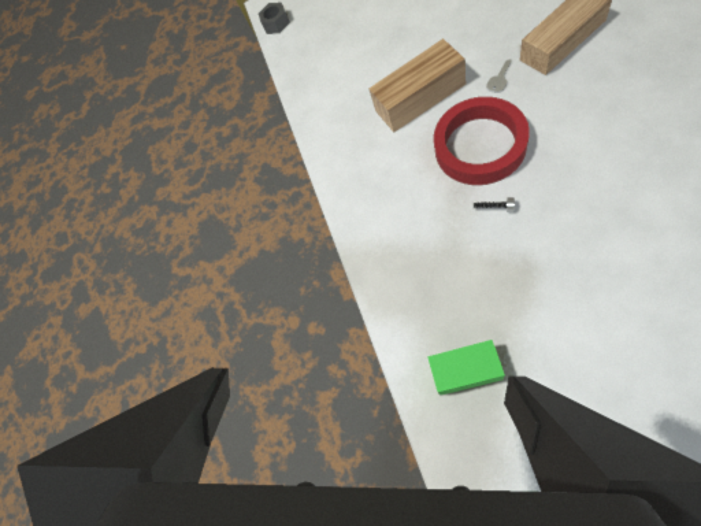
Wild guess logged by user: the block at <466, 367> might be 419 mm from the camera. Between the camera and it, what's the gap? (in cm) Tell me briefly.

The depth at the block at <466, 367> is 40.2 centimetres.

